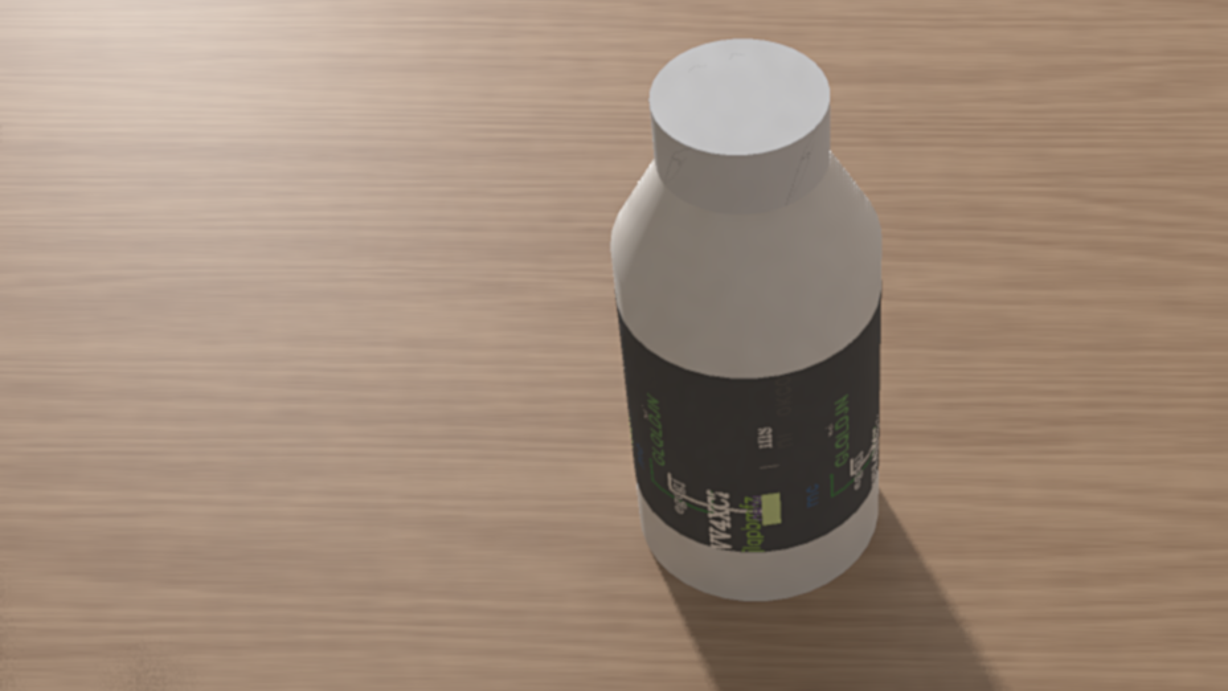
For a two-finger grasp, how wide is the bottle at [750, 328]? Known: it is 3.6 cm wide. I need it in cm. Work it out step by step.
Physical span = 3.6 cm (from the question)
No estimate is needed, so the answer is 3.6 cm.
